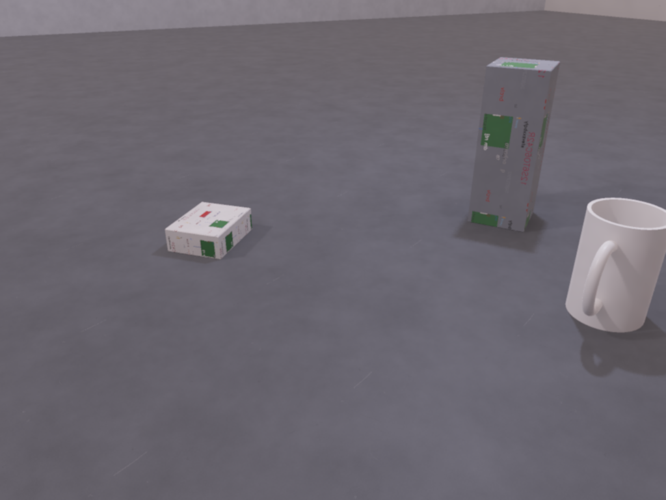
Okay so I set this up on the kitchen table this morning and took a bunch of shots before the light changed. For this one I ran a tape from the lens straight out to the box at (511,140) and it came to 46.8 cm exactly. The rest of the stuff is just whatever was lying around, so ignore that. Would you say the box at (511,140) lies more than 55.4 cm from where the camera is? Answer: no
